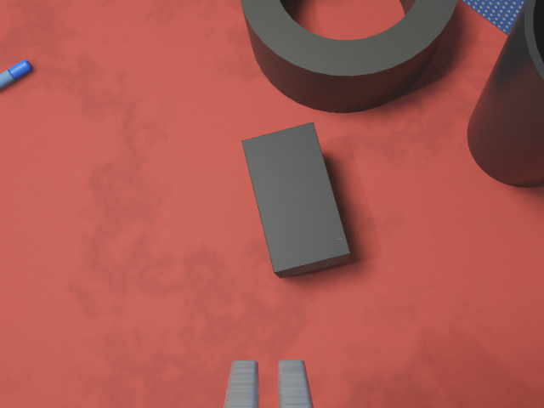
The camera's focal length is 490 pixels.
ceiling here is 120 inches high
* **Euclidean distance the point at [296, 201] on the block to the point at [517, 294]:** 5.1 inches
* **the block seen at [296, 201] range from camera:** 9.4 inches
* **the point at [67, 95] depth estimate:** 12.2 inches
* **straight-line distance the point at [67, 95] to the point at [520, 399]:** 12.2 inches
